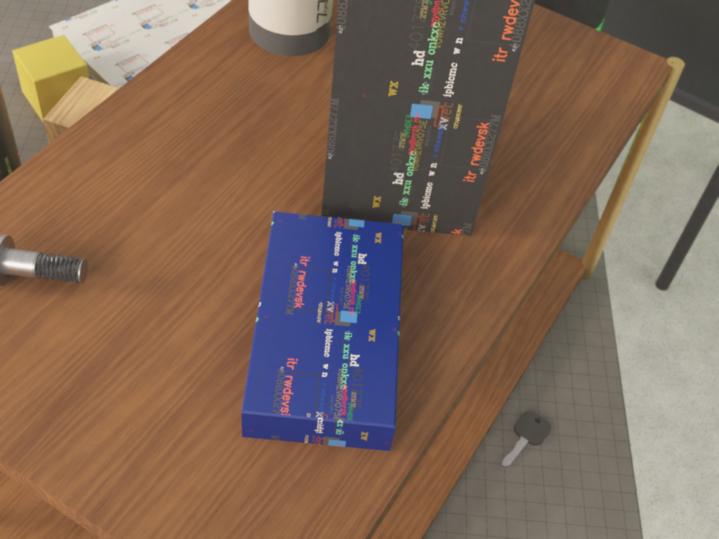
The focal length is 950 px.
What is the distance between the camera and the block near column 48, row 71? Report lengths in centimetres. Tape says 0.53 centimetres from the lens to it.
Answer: 0.53 centimetres can't be right. It looks like about 75.9 centimetres.
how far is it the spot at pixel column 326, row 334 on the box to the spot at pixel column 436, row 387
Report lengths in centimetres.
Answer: 5.4 centimetres.
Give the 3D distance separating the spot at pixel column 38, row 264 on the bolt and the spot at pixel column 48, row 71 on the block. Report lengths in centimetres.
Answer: 38.9 centimetres.
